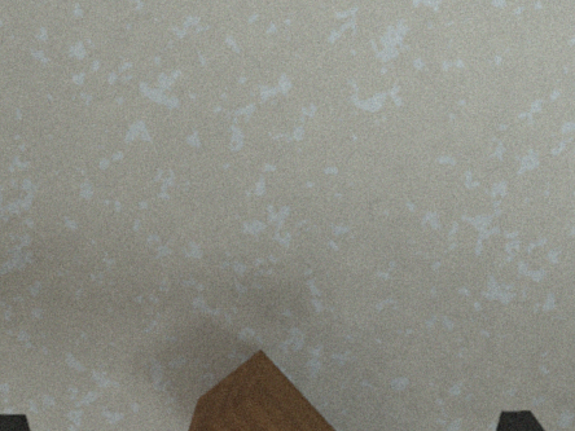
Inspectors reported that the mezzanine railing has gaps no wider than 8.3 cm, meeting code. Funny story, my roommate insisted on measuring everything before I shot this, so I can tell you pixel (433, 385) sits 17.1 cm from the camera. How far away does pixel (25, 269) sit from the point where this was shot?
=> Depth: 16.5 cm.
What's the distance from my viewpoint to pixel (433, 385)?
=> The answer is 17.1 cm.
